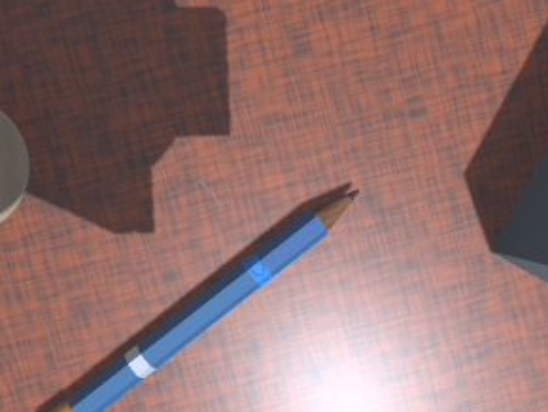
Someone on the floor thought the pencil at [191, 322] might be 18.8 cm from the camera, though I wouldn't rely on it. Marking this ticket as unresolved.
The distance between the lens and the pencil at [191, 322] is 19.8 cm.
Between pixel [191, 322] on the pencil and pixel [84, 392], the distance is 3.9 cm.
